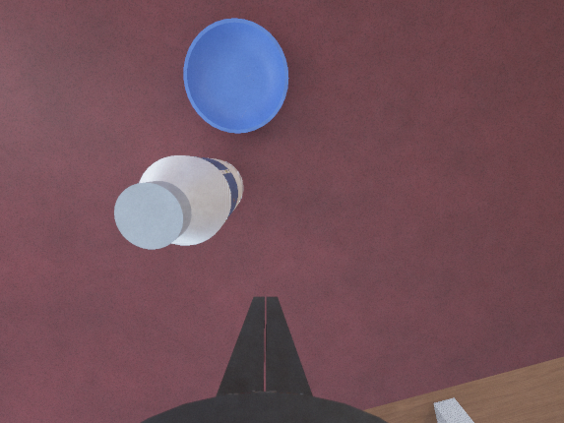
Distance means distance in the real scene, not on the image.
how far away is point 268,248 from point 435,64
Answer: ~238 mm
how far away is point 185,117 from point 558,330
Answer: ~481 mm
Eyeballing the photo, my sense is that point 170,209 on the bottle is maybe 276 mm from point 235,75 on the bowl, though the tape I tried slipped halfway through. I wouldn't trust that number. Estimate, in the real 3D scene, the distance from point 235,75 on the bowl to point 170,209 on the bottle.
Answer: ~177 mm
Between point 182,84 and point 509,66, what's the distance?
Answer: ~306 mm
